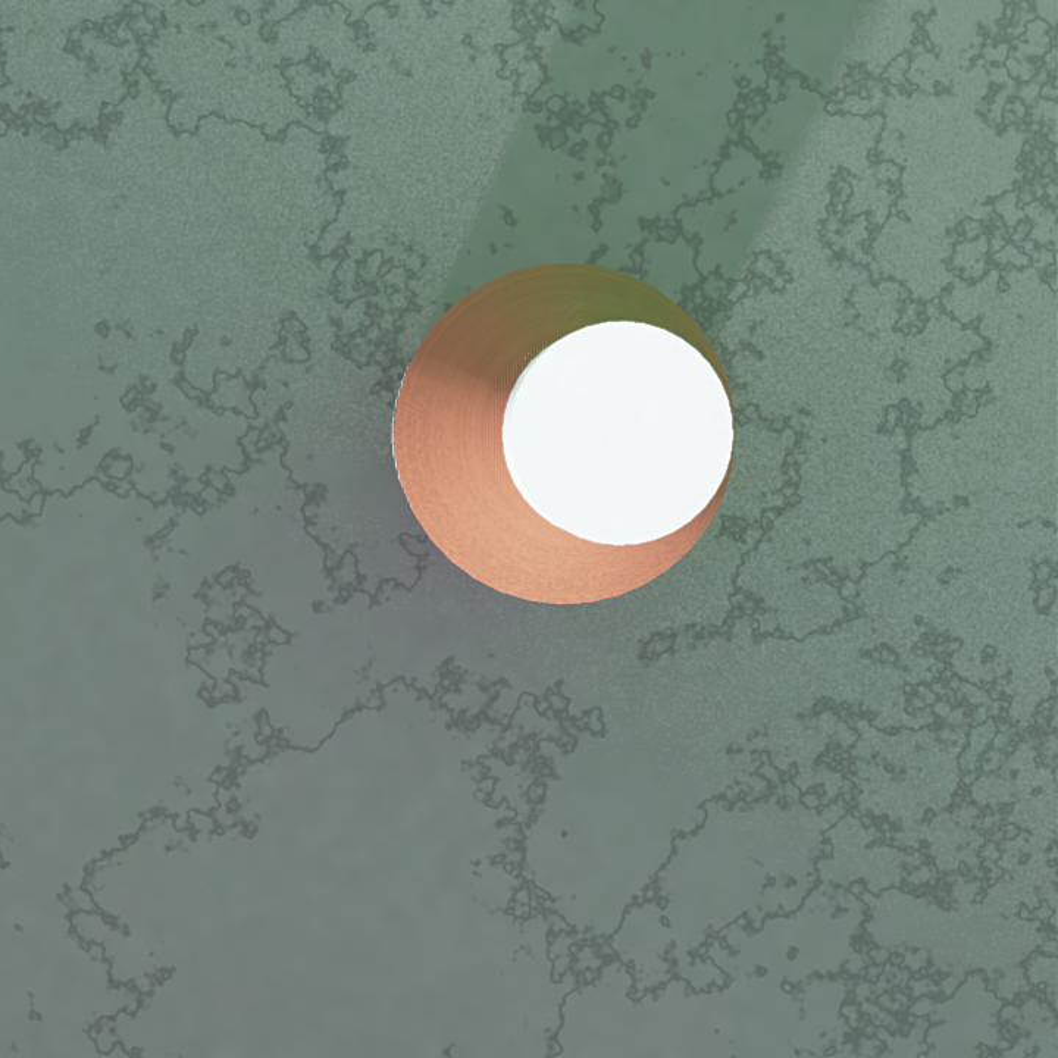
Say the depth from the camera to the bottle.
about 30.6 cm
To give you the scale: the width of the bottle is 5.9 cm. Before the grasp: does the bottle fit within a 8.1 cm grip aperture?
yep
